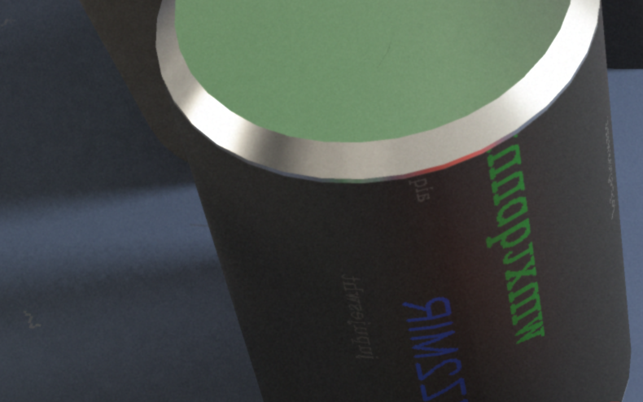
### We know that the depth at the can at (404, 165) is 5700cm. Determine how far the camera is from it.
That 5700cm doesn't fit this picture. I'd estimate 34.4cm.

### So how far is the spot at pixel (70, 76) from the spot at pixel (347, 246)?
17.5cm

